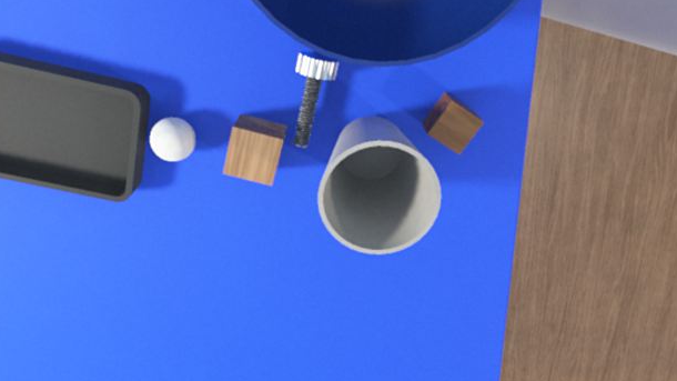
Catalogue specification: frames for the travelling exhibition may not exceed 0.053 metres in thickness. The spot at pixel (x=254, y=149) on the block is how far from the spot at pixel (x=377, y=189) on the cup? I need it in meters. approximately 0.095 metres
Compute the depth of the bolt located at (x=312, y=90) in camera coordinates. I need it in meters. approximately 0.395 metres
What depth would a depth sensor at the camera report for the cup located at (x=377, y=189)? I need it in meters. approximately 0.421 metres
